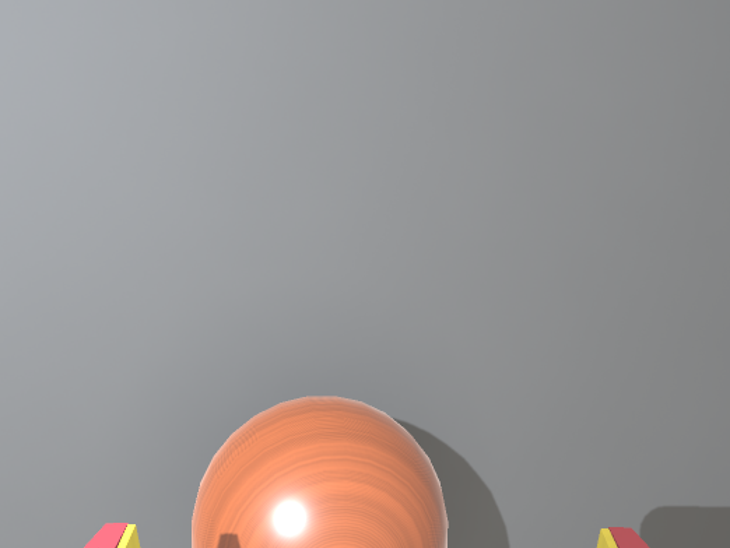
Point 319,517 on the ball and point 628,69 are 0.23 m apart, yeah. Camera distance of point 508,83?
Depth: 0.266 m.
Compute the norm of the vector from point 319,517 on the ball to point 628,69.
The answer is 0.23 m.
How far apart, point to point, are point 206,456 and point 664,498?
Straight line: 0.21 m.
